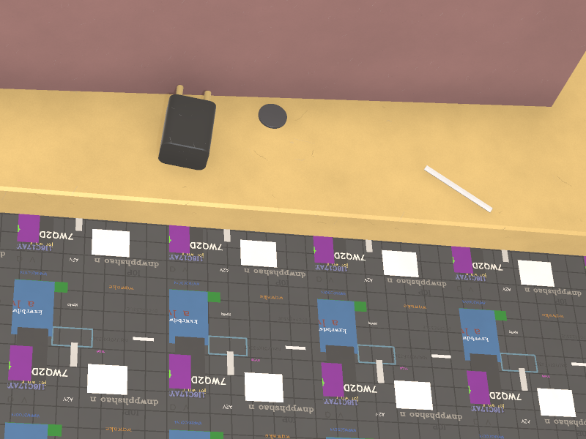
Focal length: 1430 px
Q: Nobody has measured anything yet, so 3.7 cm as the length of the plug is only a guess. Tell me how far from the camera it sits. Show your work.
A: Actual size ≈ 4.7 cm
Edges: (181, 166), (193, 97)
Size in pixels = √((193 - 181)² + (166 - 97)²) = 70 px
Depth = focal length · actual size / size in pixels = 1430 · 4.7 / 70 = 96.0 cm
